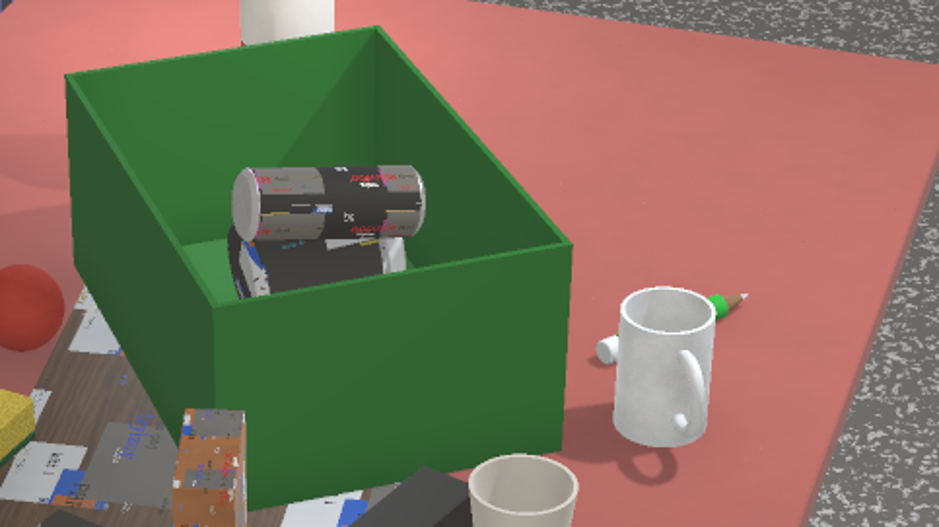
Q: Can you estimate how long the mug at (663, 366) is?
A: Somewhere around 0.4 ft.
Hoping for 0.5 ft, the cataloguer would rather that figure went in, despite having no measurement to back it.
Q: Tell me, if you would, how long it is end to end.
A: Around 0.4 ft long.
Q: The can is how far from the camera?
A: 6.8 ft.
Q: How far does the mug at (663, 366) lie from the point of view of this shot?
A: Estimated at 6.7 ft.
